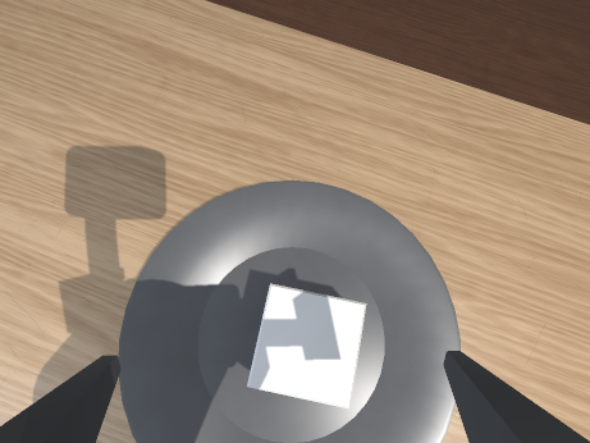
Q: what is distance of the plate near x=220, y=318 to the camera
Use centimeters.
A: 28.4
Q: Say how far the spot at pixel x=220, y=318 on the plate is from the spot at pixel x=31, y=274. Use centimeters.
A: 14.9
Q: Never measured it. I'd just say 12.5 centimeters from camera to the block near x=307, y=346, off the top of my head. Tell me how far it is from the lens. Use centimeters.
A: 22.2
